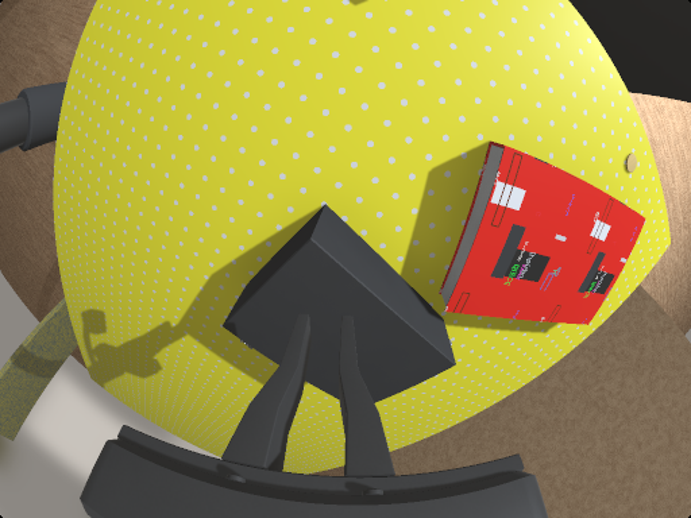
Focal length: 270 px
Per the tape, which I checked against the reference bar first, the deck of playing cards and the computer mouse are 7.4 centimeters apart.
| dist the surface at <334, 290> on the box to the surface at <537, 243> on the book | 15.8 centimeters |
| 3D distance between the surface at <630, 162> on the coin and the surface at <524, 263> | 16.8 centimeters |
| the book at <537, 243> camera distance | 16.9 centimeters |
